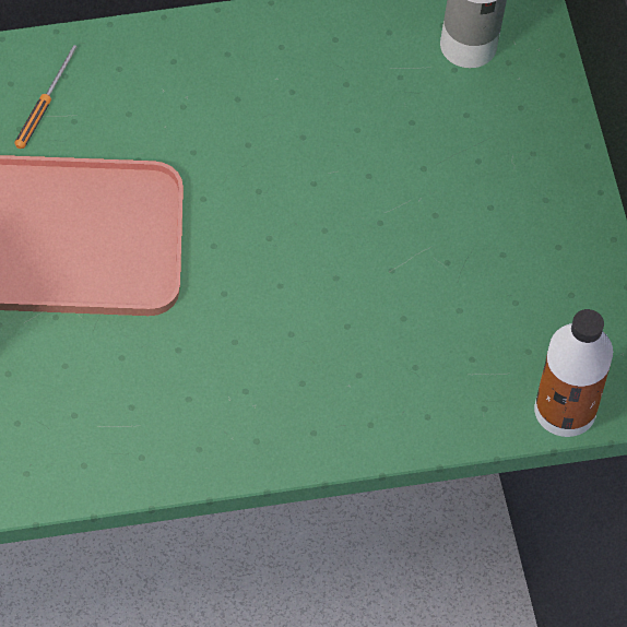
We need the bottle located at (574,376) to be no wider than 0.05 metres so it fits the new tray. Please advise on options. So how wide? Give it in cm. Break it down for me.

Depth ≈ 356.2 cm
Edge pixels: (544, 364), (606, 380)
Size in pixels = sqrt((606 - 544)^2 + (380 - 364)^2) = 64 px
Focal length ≈ 3670 px
Real size = depth * size in pixels / focal length = 356.2 * 64 / 3670 = 6.2 cm
